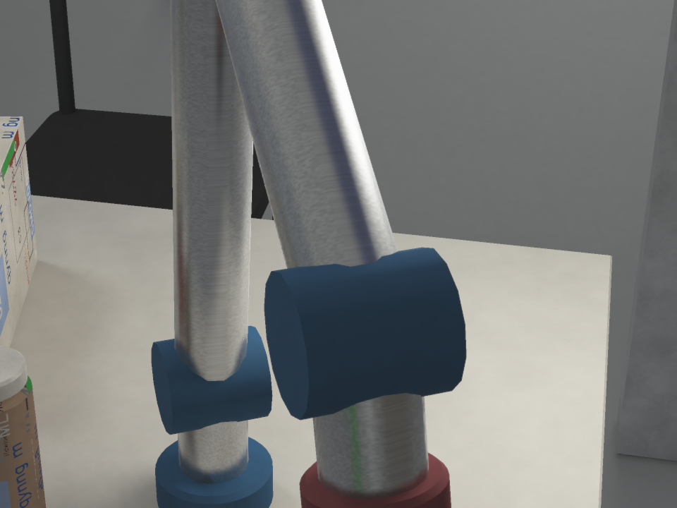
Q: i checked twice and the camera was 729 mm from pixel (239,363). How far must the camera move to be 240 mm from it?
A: 489 mm
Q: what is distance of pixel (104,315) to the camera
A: Around 964 mm
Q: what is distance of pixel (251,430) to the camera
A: Around 849 mm
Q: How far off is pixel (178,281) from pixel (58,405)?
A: Around 214 mm
